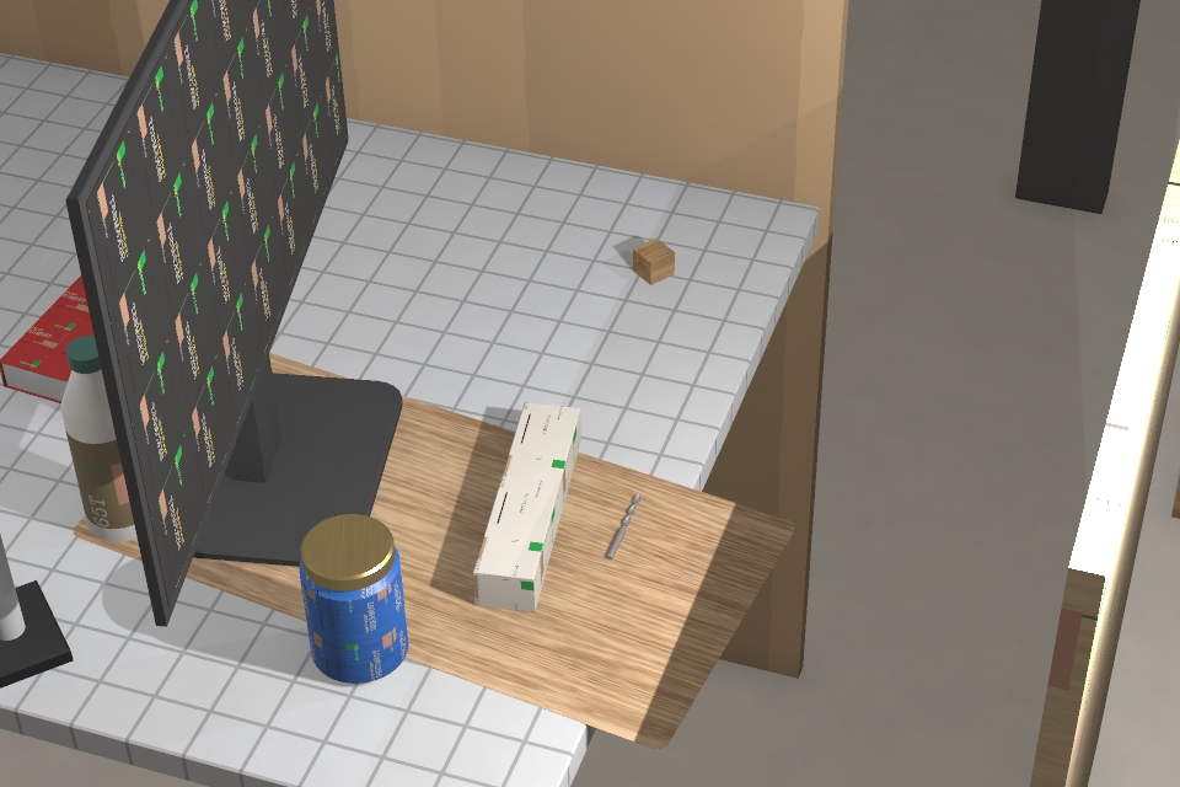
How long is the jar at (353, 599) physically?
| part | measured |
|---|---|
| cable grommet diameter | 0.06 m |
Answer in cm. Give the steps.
Distance from the camera ≈ 164.3 cm
Edge pixels: (342, 516), (366, 681)
Span in pixels = √((366 − 342)² + (681 − 516)²) = 167 px
Focal length ≈ 2230 px
Actual span = distance from the camera × span in pixels ÷ focal length = 164.3 × 167 ÷ 2230 = 12.3 cm
